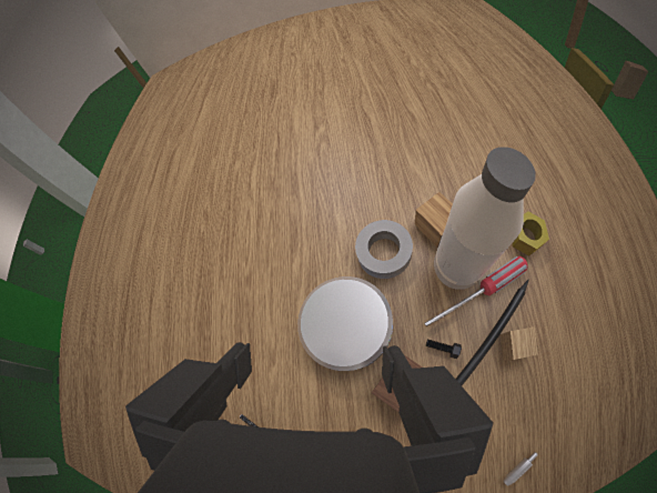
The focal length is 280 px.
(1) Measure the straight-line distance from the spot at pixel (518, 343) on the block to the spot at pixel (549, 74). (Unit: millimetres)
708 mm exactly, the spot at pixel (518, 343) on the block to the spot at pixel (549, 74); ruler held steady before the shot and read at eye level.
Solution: 708
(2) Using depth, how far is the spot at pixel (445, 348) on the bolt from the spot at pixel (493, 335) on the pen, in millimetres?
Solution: 67
